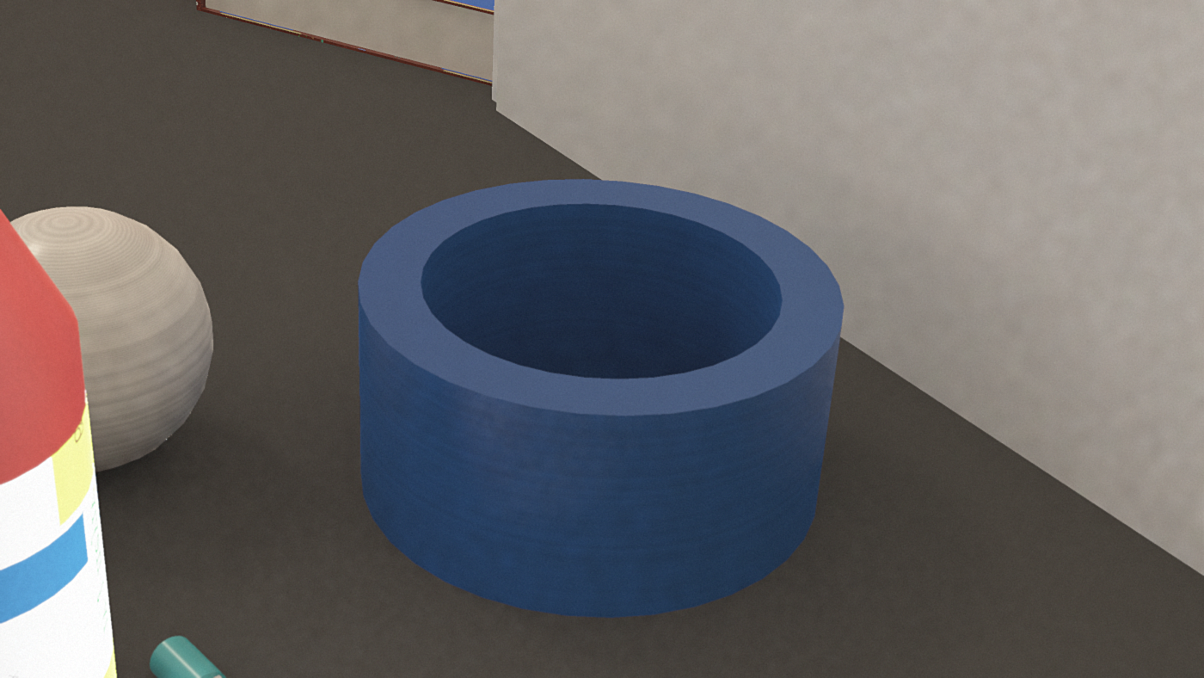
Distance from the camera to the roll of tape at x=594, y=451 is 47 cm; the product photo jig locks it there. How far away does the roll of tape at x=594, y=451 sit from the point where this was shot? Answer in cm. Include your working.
Depth = 47.0 cm (given)
There's nothing to calculate: the depth is 47.0 cm.
